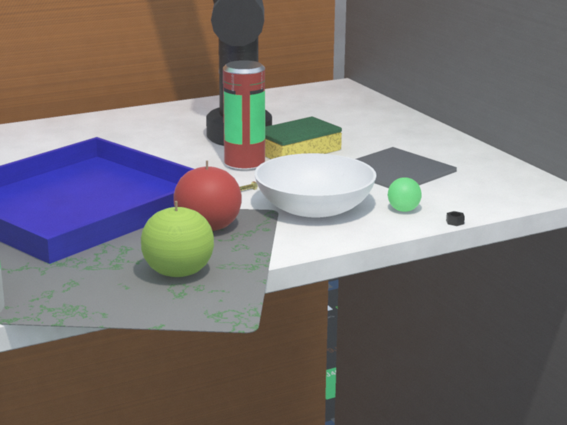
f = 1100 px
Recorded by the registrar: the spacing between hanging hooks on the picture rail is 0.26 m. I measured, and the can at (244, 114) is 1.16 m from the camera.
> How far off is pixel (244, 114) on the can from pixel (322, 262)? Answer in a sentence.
The segment joining pixel (244, 114) on the can and pixel (322, 262) has a length of 0.24 m.
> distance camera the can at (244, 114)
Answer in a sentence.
The range from the camera to the can at (244, 114) is 1.16 m.
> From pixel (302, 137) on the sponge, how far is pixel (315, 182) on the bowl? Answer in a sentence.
The segment joining pixel (302, 137) on the sponge and pixel (315, 182) on the bowl has a length of 0.1 m.
